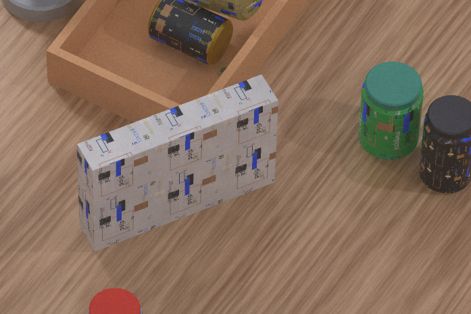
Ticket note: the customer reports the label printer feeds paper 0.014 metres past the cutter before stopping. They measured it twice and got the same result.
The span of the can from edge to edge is 0.07 metres.
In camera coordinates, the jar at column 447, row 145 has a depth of 4.66 metres.
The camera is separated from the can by 4.87 metres.
